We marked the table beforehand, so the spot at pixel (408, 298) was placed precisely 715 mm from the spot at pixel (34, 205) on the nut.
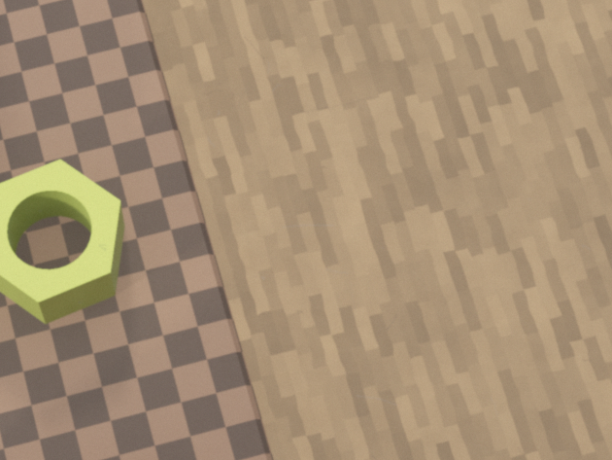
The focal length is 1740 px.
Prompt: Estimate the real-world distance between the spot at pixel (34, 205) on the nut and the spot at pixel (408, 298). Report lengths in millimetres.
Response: 715 mm

